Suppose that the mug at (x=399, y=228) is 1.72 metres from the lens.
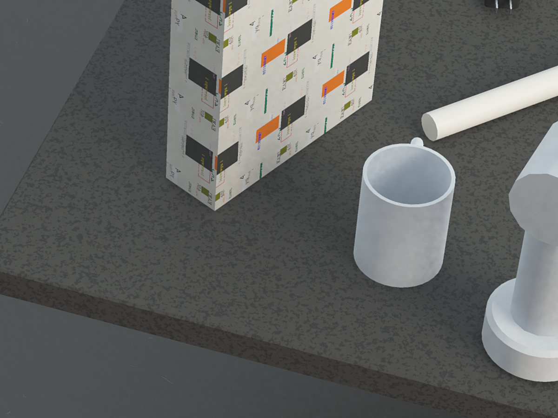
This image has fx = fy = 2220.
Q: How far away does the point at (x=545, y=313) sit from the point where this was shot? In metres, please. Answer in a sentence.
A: It's 1.67 metres away.
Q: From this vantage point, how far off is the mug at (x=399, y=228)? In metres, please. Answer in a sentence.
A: It's 1.72 metres away.
